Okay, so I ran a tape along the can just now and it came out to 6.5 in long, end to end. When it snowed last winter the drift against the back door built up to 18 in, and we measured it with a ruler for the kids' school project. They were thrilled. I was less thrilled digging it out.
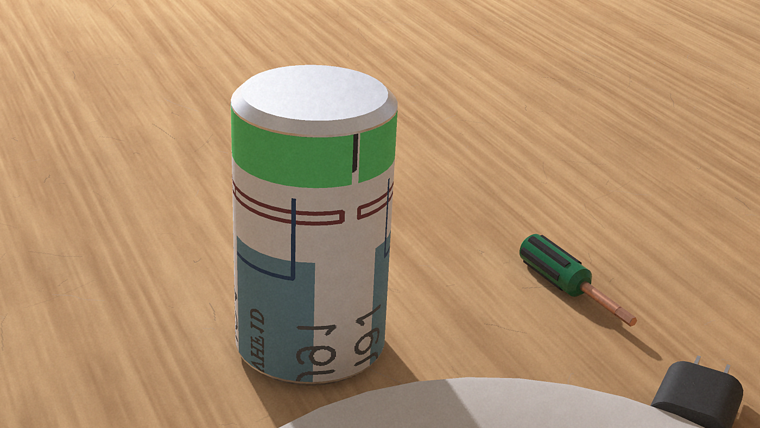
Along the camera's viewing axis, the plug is 22 in out.
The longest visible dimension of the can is 6.5 in.
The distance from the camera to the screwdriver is 26.4 in.
